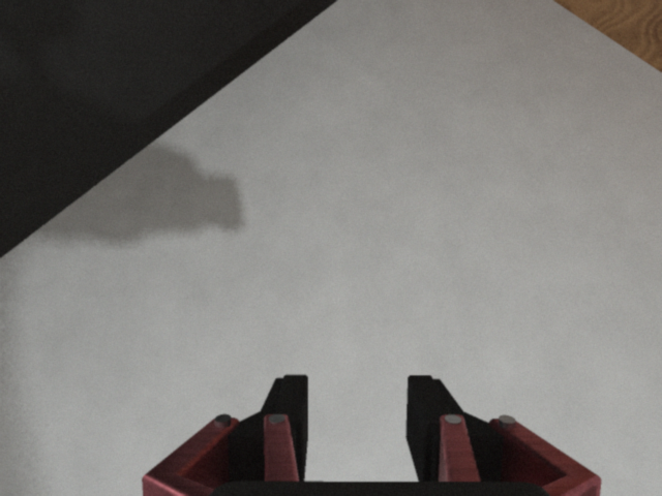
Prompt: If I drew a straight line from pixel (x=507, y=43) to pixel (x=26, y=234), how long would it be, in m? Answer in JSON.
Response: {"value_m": 0.676}

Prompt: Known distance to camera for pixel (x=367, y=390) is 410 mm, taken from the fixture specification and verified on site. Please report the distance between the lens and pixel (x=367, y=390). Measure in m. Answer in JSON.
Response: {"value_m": 0.41}

